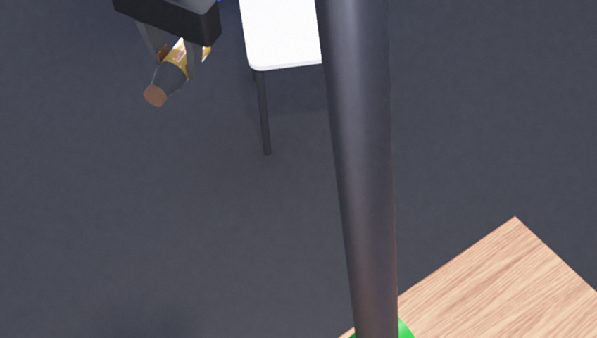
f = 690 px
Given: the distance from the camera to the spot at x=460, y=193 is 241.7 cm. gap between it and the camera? 241.7 cm
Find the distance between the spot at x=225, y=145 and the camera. 258 cm
